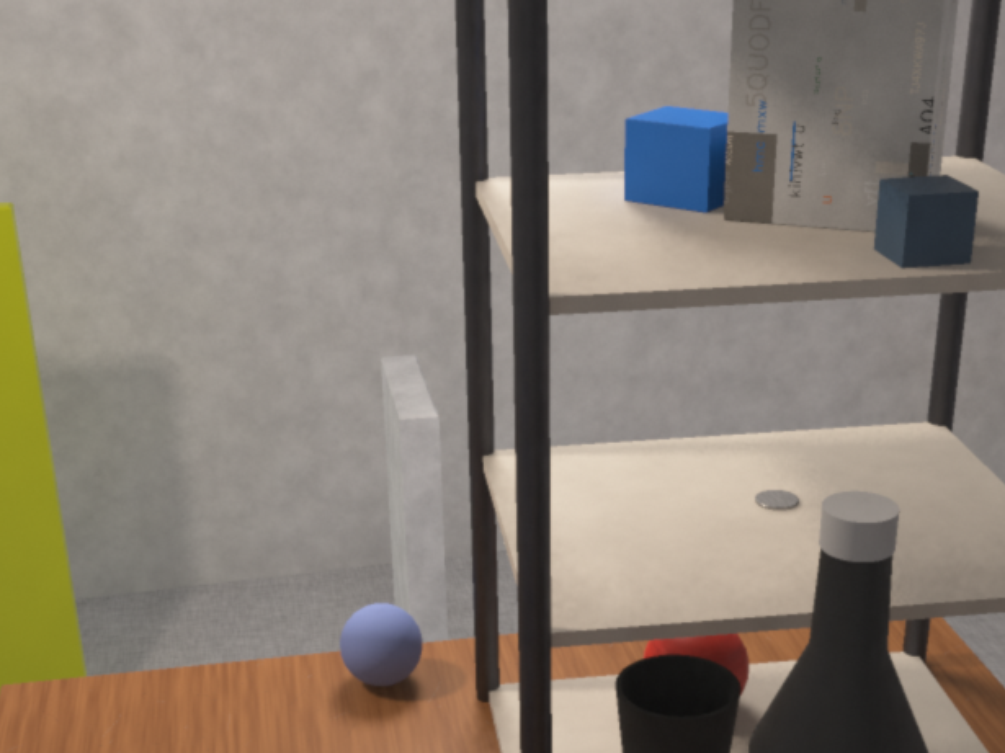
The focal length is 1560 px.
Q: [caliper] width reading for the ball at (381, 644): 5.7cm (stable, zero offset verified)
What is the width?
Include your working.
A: Physical size ≈ 5.7 cm (from the question)
Answer: 5.7 cm
